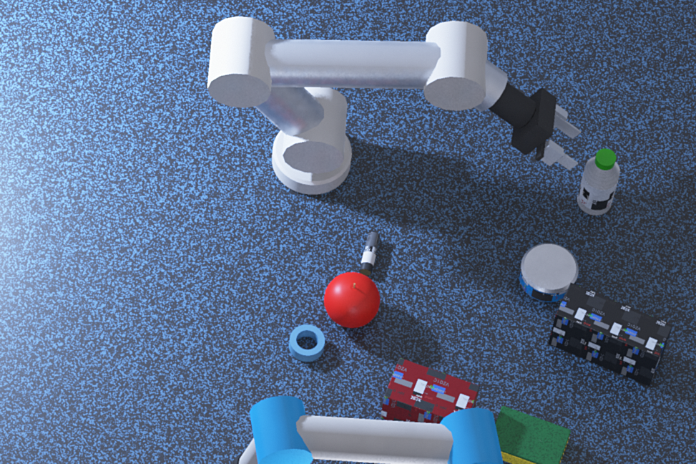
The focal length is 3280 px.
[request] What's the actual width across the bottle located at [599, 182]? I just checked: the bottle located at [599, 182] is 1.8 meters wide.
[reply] About 0.05 meters, going by the photo. Is 1.8 meters a typo?
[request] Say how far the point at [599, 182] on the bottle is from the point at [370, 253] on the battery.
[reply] About 0.35 meters apart.
